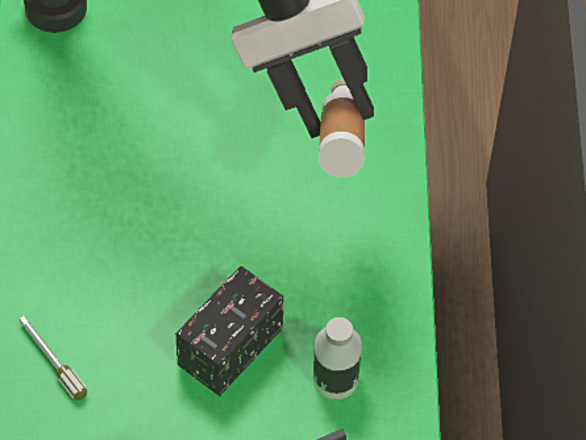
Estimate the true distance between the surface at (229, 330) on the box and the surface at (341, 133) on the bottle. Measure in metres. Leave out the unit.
0.28
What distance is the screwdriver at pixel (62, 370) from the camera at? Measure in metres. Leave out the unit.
2.48
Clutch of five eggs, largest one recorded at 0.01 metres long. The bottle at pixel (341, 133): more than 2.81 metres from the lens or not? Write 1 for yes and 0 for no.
0
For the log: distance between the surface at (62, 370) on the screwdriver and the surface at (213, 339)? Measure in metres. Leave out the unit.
0.19
